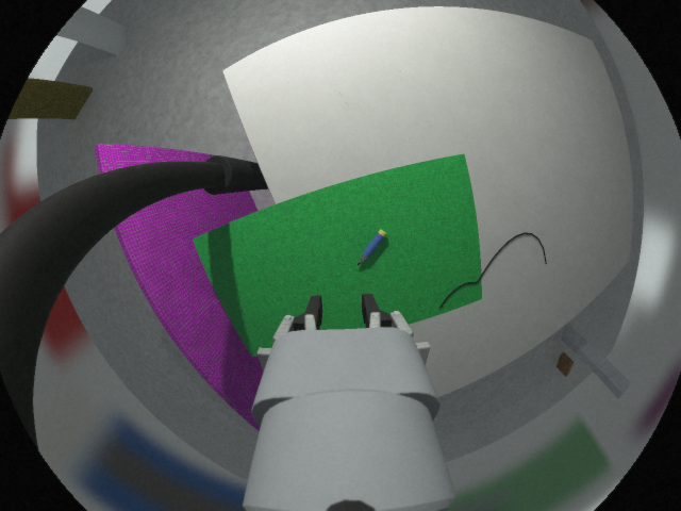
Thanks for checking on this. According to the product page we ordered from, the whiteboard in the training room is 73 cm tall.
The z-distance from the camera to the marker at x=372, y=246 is 46.7 cm.
